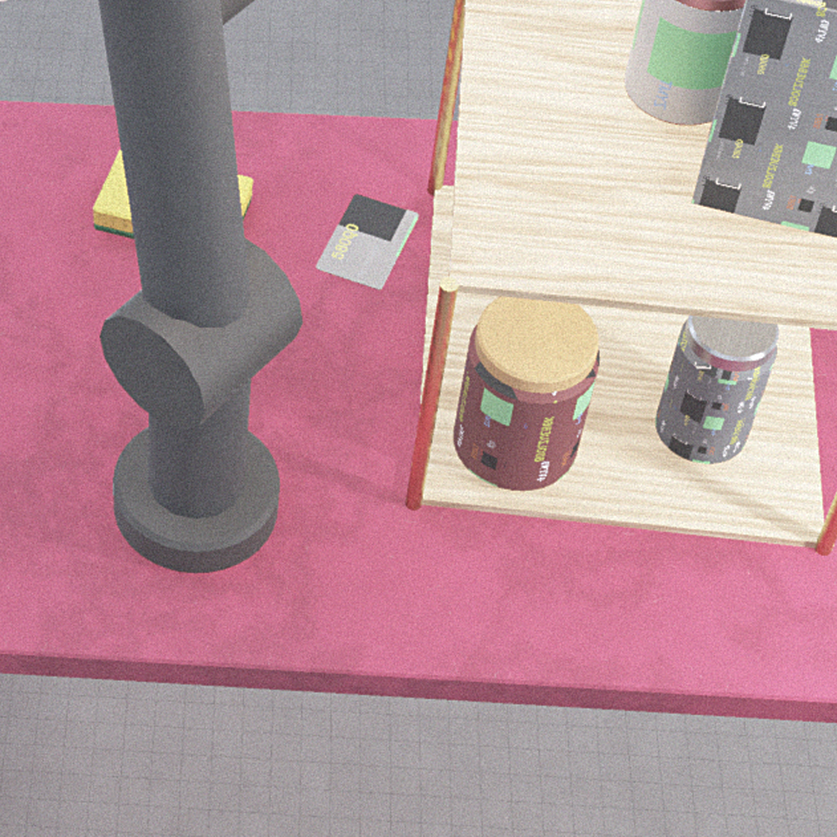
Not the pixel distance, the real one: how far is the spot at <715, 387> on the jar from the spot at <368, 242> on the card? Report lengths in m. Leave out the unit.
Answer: 0.32
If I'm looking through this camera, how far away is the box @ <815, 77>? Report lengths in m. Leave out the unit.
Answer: 1.33
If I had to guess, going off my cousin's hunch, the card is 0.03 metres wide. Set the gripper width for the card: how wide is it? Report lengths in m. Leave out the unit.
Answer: 0.05
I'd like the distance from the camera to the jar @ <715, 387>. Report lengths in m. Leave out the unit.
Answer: 1.52
